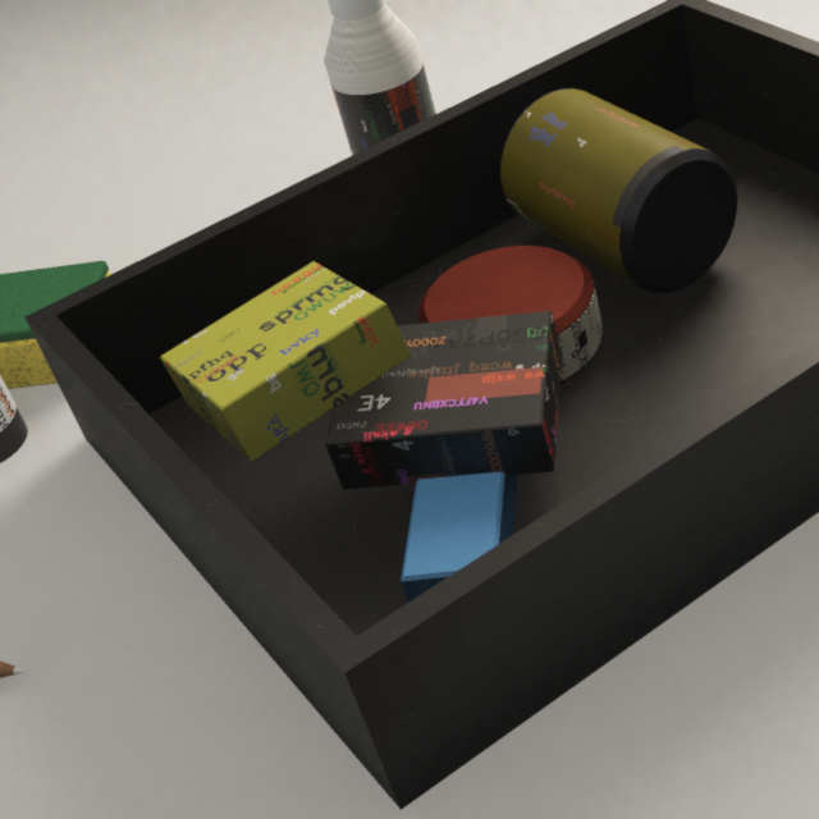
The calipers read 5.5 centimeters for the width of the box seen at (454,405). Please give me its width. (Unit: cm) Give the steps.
True span = 5.5 cm (as stated)
There's nothing to calculate: the width is 5.5 cm.
